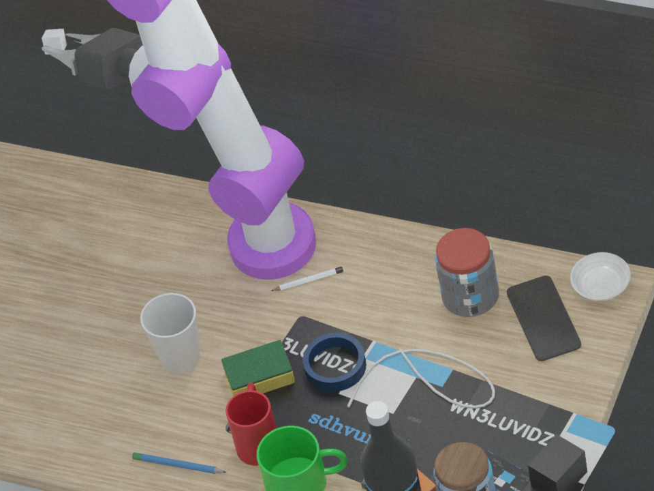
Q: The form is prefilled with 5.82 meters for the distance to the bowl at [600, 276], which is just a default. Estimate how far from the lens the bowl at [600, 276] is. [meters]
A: 4.85 meters.
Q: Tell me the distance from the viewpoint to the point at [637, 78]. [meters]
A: 4.72 meters.
